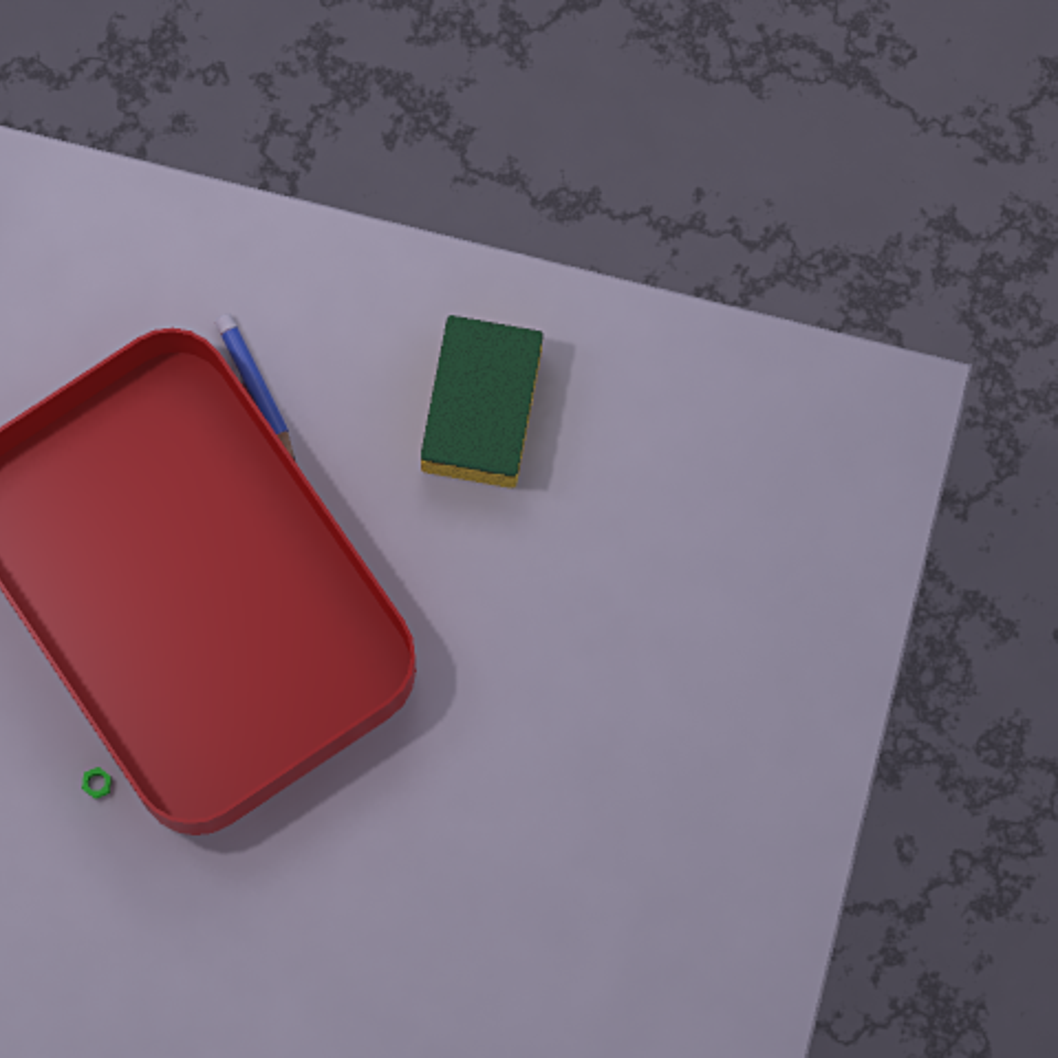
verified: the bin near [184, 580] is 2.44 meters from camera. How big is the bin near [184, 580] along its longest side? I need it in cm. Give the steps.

Distance = 244.0 cm (given)
Endpoints: (57, 390), (312, 769)
Span in pixels = √((312 − 57)² + (769 − 390)²) = 457 px
Focal length ≈ 3840 px
Real span = distance × span in pixels ÷ focal length = 244.0 × 457 ÷ 3840 = 29.0 cm
